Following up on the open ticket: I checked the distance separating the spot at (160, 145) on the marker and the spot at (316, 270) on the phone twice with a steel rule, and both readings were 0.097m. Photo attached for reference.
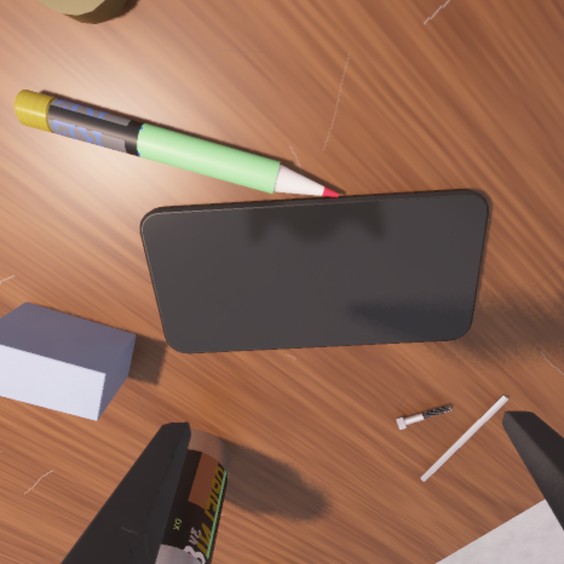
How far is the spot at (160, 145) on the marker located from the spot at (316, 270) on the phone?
0.097m
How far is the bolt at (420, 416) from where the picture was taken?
About 0.245m
